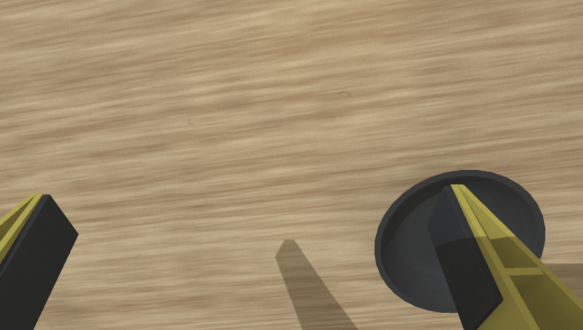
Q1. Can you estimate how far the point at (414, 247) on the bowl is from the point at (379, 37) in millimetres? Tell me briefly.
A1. ~109 mm

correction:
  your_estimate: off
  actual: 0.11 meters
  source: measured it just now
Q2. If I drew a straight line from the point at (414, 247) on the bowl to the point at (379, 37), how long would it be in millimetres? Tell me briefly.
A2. According to the information above, 110 mm.

